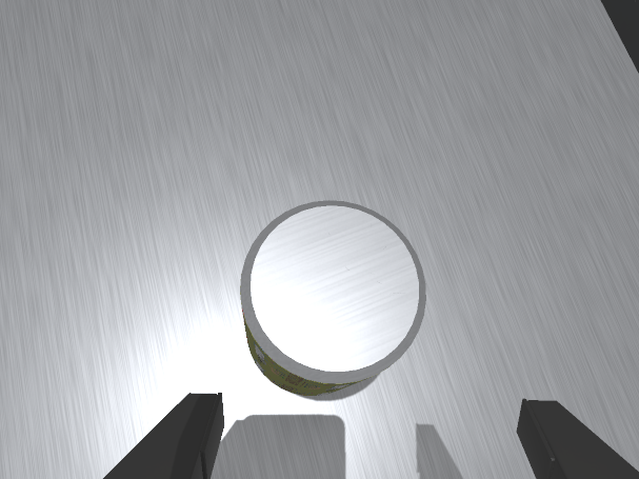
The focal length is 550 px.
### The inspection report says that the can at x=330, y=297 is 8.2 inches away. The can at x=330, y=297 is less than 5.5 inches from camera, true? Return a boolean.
false

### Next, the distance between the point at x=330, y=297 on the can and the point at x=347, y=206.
roughly 1.5 inches

